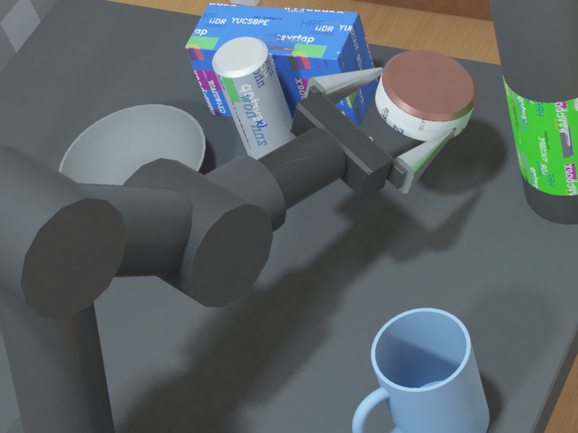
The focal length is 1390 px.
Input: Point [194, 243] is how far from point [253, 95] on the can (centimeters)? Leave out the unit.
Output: 29.7
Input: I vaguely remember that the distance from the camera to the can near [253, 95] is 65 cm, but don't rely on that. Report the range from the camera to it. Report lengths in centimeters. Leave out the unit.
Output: 128.4
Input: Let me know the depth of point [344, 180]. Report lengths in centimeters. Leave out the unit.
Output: 115.5
